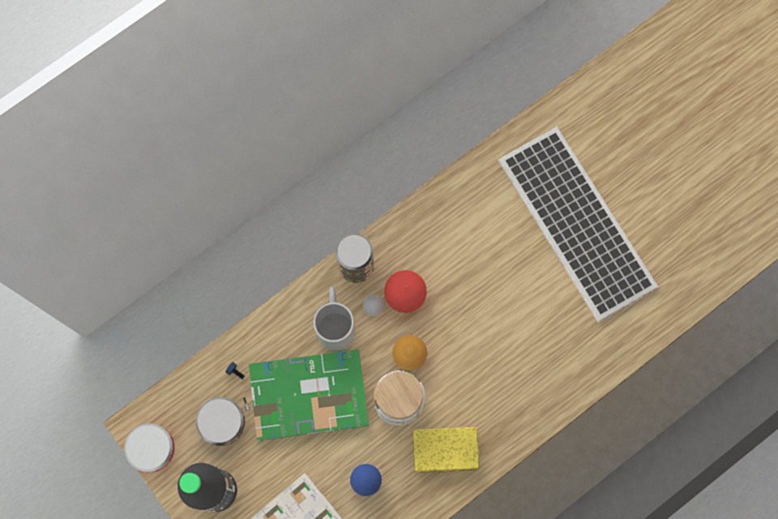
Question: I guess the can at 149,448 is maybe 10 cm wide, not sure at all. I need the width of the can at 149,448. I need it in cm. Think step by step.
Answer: Depth ≈ 220.0 cm
Opposite edges: (132, 465), (167, 430)
Size in the image = √((167 - 132)² + (465 - 430)²) = 49 px
Focal length ≈ 1240 px
Physical size = depth · size in the image / focal length = 220.0 · 49 / 1240 = 8.7 cm
